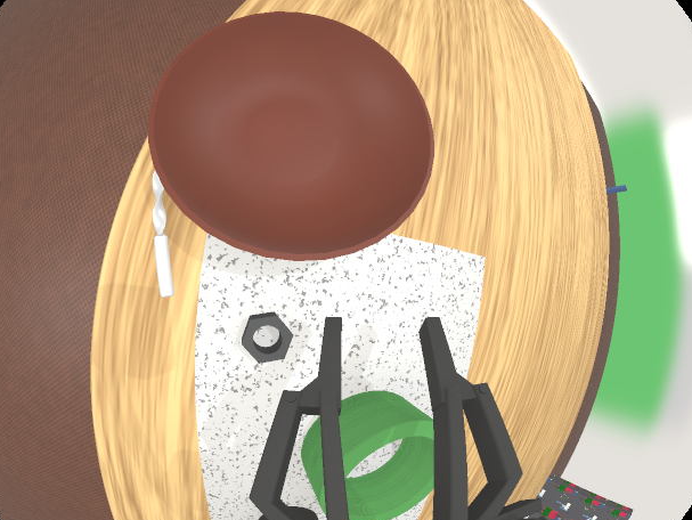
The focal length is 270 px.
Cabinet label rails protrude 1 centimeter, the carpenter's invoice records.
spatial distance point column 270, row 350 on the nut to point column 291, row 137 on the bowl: 13 centimeters.
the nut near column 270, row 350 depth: 14 centimeters.
